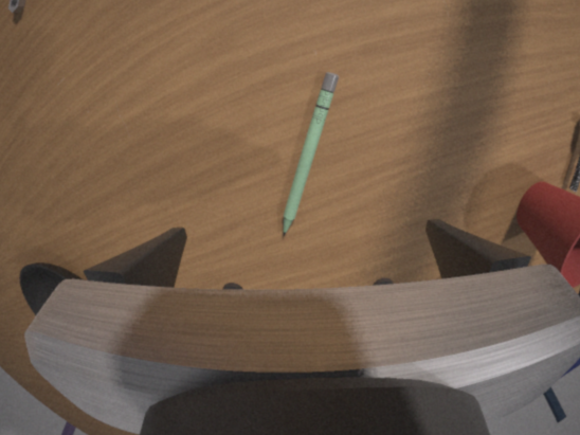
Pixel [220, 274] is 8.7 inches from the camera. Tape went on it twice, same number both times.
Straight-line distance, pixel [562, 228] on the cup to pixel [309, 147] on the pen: 7 inches.
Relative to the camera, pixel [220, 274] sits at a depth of 8.7 inches.
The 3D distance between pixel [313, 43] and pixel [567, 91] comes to 8 inches.
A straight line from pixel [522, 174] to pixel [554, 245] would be 2.5 inches long.
